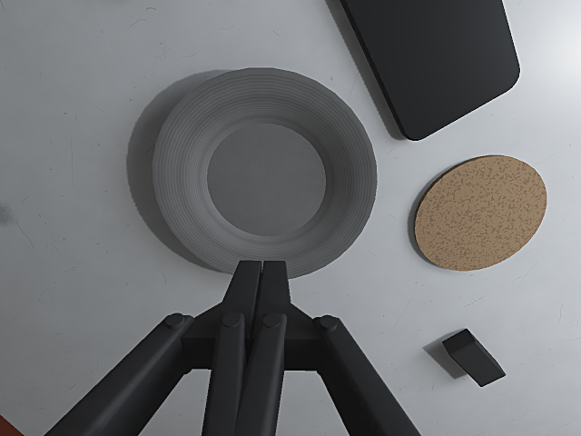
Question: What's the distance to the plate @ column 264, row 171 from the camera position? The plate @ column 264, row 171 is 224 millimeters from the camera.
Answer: 224 millimeters

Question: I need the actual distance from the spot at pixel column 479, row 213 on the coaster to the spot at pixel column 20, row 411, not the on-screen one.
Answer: approx. 522 millimeters

